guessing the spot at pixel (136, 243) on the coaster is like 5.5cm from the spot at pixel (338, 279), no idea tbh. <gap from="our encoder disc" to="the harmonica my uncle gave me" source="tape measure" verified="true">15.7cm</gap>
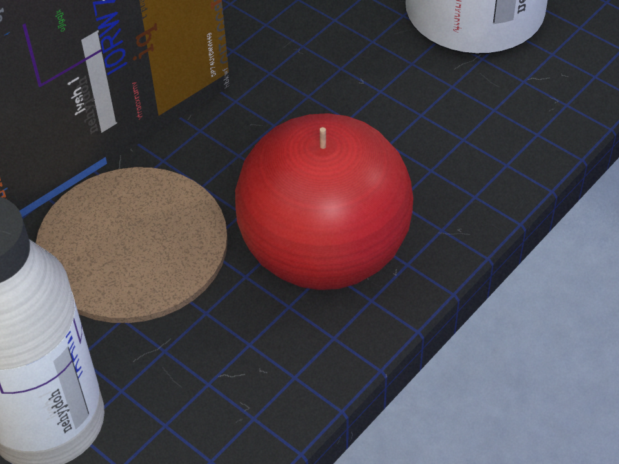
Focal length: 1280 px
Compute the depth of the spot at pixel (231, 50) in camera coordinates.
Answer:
About 66.6cm.
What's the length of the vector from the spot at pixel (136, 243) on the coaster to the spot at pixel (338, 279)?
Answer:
I'd say 10.3cm.
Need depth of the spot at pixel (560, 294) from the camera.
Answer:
Around 164.9cm.
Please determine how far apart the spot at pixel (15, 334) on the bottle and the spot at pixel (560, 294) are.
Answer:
That's roughly 127.6cm.
